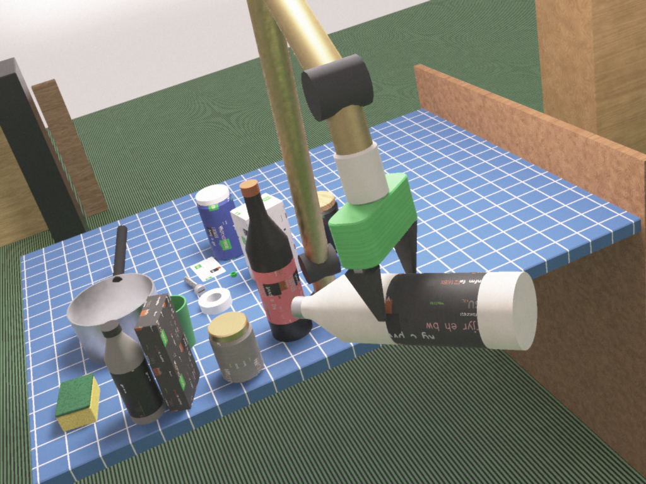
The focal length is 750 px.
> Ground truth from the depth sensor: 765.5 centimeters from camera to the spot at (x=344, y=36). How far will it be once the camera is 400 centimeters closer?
365.5 centimeters.
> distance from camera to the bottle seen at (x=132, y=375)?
Approx. 156.6 centimeters.
